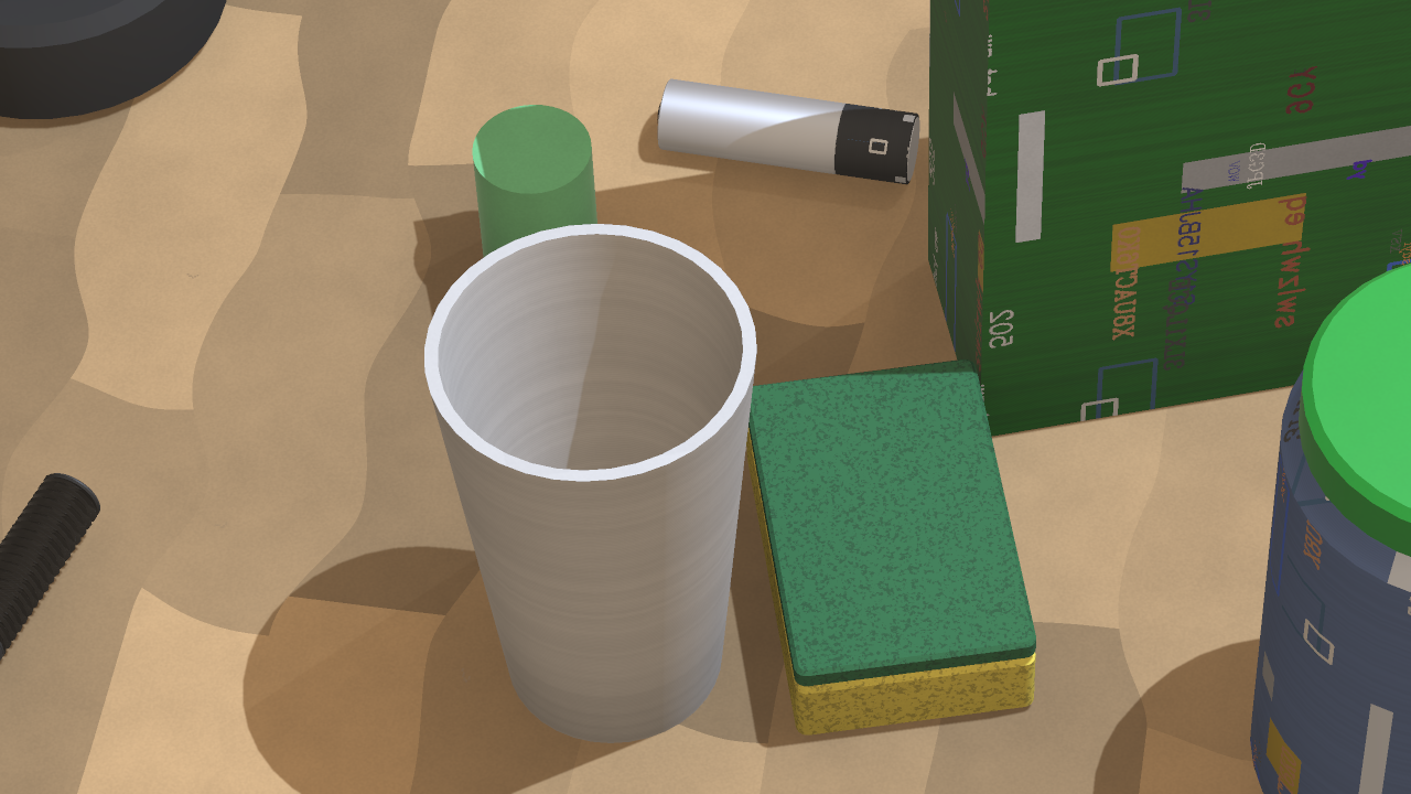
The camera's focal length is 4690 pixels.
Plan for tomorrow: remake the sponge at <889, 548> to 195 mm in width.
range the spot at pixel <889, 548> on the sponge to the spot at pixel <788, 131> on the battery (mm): 143
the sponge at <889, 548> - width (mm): 58
